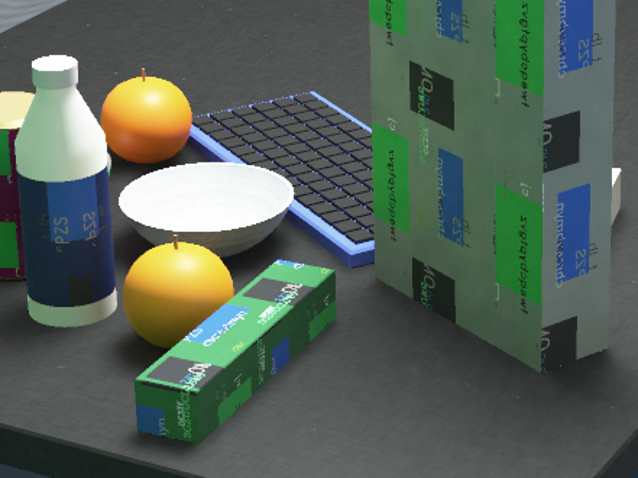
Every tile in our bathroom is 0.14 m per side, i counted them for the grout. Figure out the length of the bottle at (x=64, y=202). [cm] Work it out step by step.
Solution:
Distance from the camera ≈ 158.2 cm
Edges: (53, 55), (74, 325)
Size in the image = √((74 − 53)² + (325 − 55)²) = 271 px
Focal length ≈ 2350 px
True size = distance from the camera × size in the image ÷ focal length = 158.2 × 271 ÷ 2350 = 18.2 cm
